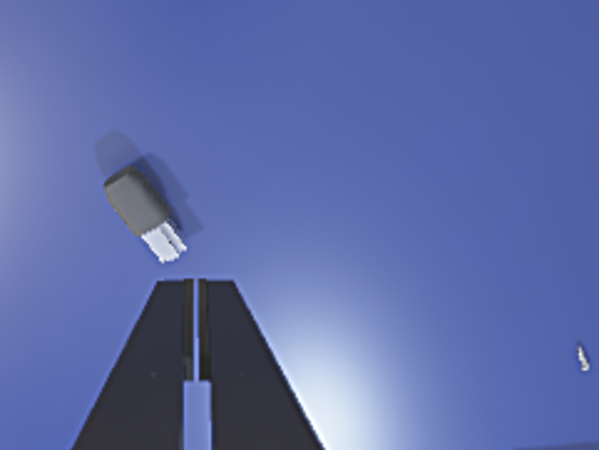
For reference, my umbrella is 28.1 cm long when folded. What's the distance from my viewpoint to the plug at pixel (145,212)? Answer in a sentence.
The plug at pixel (145,212) is at a depth of 20.3 cm.
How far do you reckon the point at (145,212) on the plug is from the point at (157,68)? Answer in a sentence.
The distance from the point at (145,212) on the plug to the point at (157,68) is 5.3 cm.
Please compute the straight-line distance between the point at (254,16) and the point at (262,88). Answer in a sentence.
In the real scene, the point at (254,16) and the point at (262,88) are separated by 2.7 cm, point to point.
